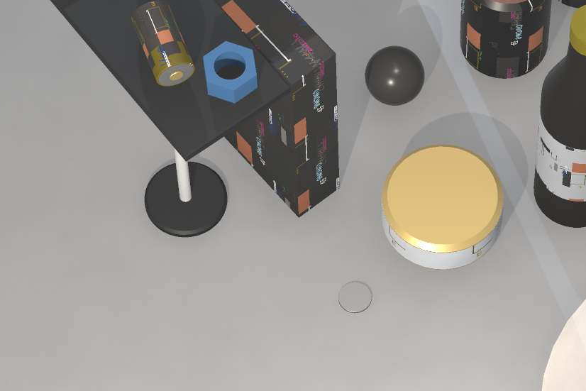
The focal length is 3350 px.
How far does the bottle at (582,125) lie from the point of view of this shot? 2.22 m.
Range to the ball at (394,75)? 2.37 m.
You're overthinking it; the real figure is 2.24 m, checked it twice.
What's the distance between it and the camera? 2.24 m.
